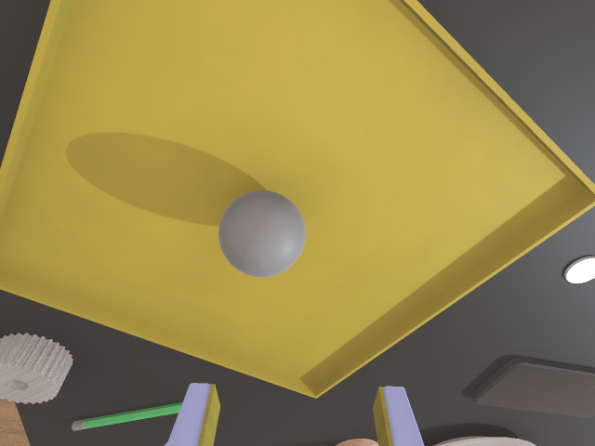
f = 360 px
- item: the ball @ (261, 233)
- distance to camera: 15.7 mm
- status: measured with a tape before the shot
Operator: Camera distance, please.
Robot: It looks closer to 15.7 cm, so I'd double-check that 15.7 mm.
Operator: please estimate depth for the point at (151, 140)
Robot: 17 cm
